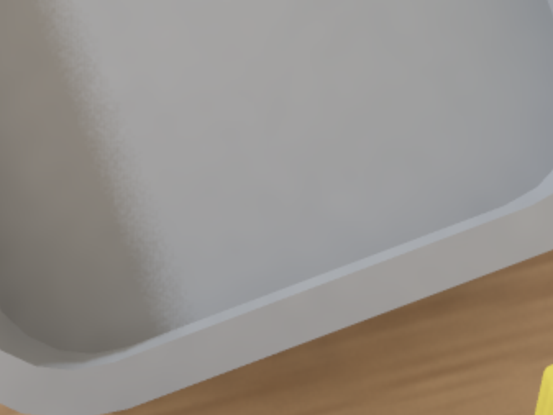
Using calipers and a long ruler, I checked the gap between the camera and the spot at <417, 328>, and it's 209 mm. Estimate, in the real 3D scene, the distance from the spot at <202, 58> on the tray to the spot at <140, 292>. approx. 47 mm
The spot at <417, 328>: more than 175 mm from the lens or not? yes
